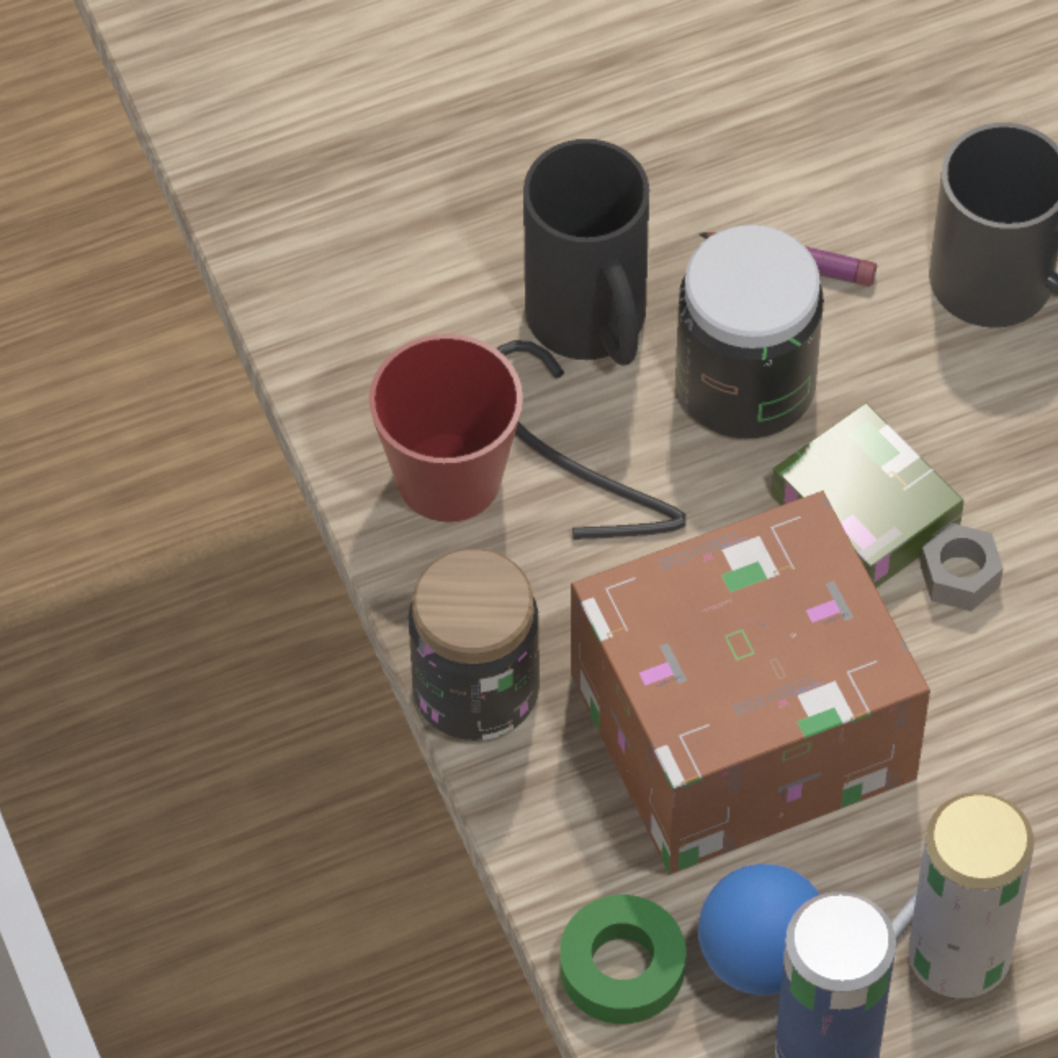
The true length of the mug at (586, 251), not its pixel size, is 0.12 meters.
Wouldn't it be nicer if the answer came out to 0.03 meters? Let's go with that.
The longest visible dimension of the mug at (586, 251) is 0.12 meters.
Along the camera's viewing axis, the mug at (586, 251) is 2.34 meters out.
